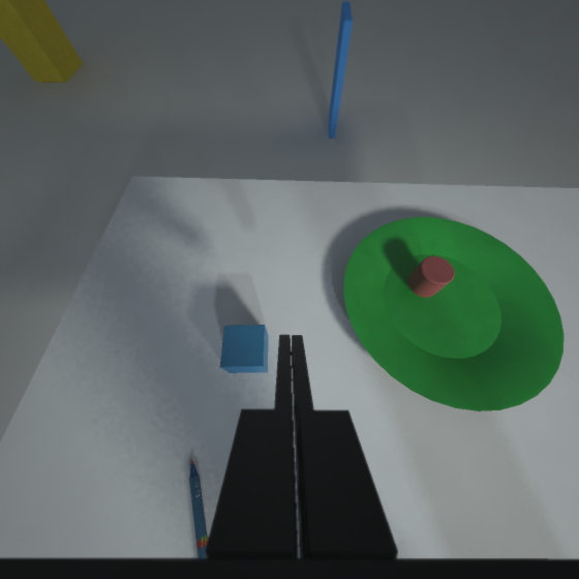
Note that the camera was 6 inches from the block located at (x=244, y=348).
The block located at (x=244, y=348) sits 6 inches from the camera.
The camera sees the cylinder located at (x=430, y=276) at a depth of 7 inches.
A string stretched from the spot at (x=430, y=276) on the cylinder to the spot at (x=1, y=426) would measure 46 inches.
